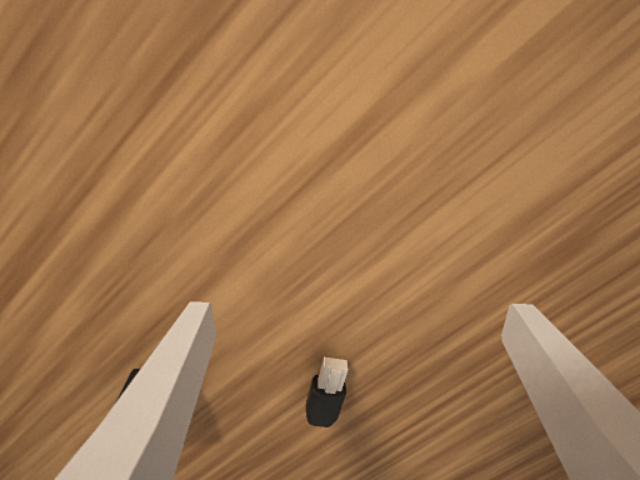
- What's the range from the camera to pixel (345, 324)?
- 20.3cm
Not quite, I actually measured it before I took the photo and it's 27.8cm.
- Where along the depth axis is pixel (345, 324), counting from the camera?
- 27.8cm
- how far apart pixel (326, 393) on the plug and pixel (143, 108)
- 20.6cm
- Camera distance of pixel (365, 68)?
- 20.5cm
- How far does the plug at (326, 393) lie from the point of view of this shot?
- 28.3cm
